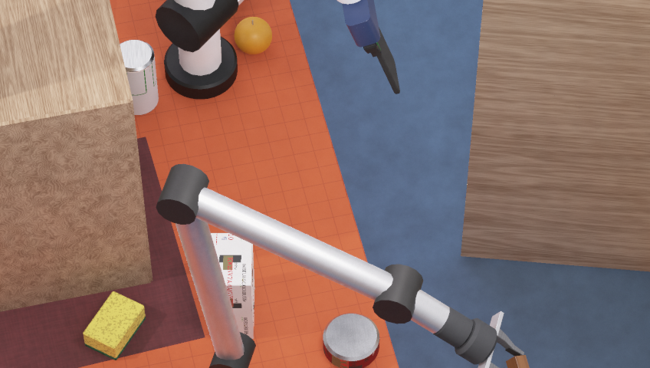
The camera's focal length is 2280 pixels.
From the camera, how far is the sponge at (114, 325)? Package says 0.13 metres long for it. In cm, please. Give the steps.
True span = 13.0 cm (your figure)
Opposite edges: (96, 350), (132, 299)
Span in the image = sqrt((132 - 96)^2 + (350 - 299)^2) = 62 px
Depth = focal length * true span / span in the image = 2280 * 13.0 / 62 = 478.1 cm
